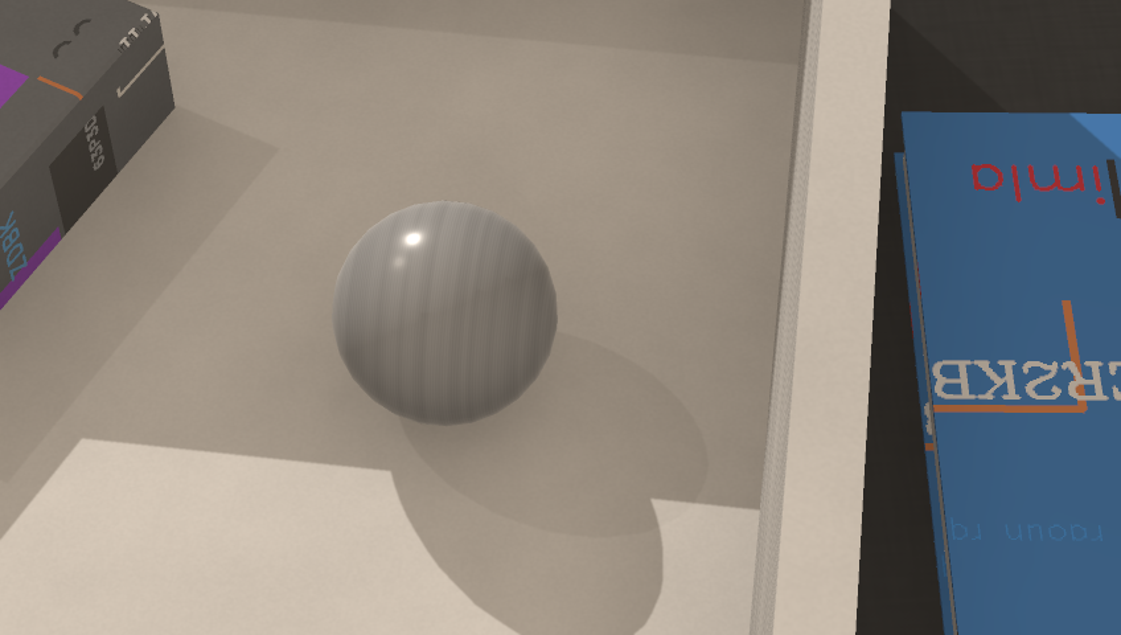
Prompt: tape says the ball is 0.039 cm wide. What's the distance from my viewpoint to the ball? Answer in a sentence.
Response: I'd estimate 0.409 metres.

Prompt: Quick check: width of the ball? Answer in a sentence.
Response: That 0.039 cm doesn't fit this picture. I'd estimate 0.039 metres.

